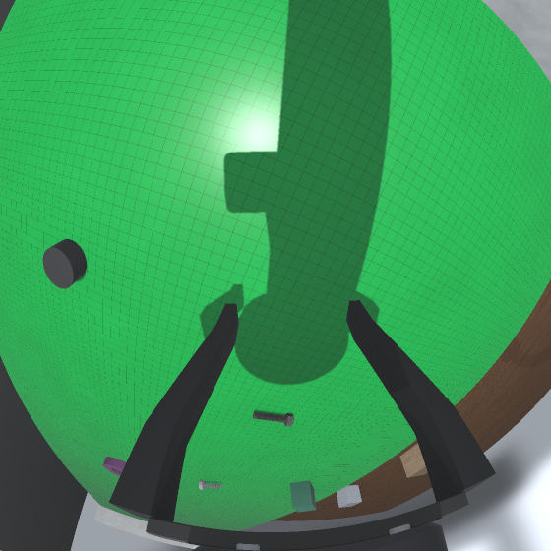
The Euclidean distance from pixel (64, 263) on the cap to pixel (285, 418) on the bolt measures 25.2 cm.
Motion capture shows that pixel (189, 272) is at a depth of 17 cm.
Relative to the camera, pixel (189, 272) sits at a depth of 17 cm.
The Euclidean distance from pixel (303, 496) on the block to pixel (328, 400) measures 27.2 cm.
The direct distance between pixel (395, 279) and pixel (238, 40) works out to 19.5 cm.
